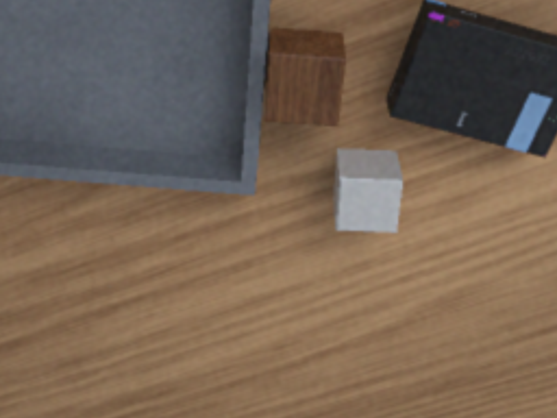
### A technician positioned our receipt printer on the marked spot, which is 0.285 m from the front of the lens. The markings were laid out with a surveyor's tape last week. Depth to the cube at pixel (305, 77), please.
0.358 m

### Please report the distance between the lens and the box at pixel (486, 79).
0.37 m

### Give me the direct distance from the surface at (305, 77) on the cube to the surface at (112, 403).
0.285 m

